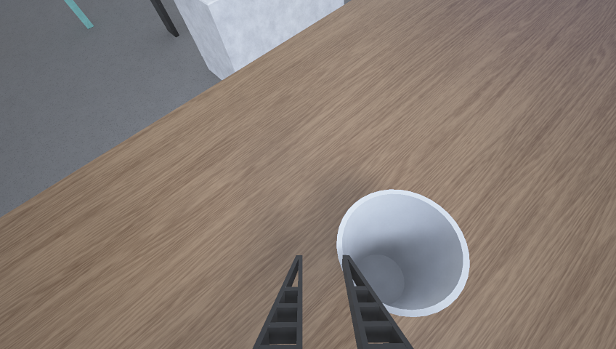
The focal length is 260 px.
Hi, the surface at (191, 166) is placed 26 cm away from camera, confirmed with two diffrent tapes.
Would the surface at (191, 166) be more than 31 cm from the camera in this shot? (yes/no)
No.
